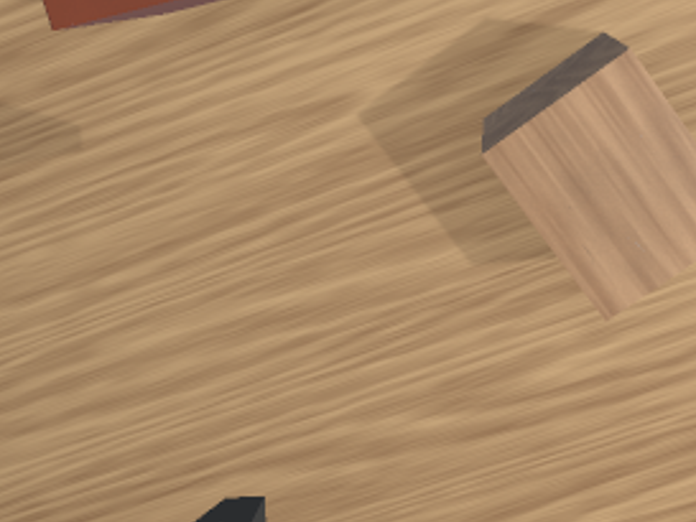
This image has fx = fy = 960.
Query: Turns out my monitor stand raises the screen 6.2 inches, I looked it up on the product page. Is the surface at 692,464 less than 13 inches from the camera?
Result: Nope
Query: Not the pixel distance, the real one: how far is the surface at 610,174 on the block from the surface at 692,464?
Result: 6 inches
